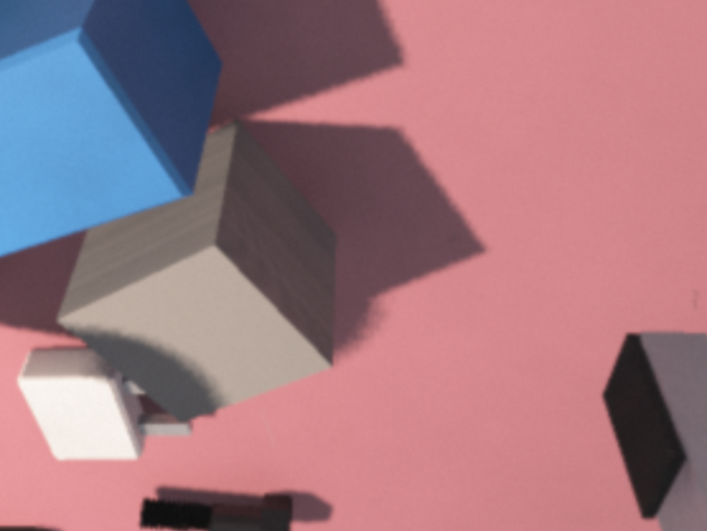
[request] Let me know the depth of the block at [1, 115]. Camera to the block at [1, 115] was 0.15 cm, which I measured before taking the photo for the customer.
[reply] That 0.15 cm doesn't fit this picture. I'd estimate 0.148 metres.
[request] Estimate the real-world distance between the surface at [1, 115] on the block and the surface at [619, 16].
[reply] about 0.129 metres
